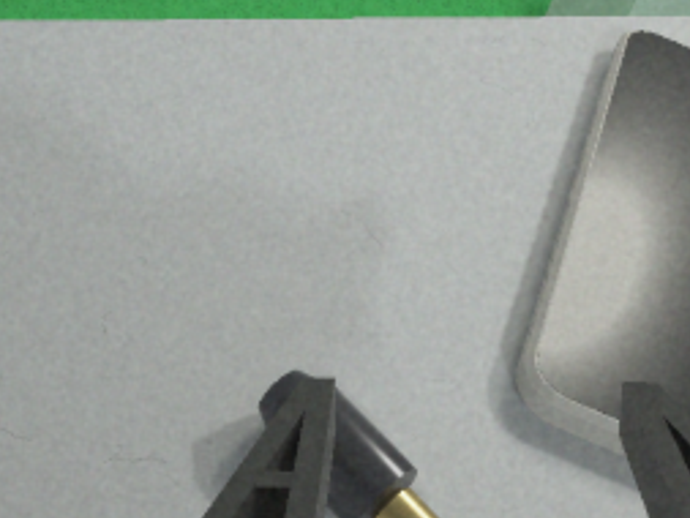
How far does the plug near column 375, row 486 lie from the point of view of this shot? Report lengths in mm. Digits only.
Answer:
175
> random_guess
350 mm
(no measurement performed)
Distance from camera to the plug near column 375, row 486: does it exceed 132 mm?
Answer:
Yep.
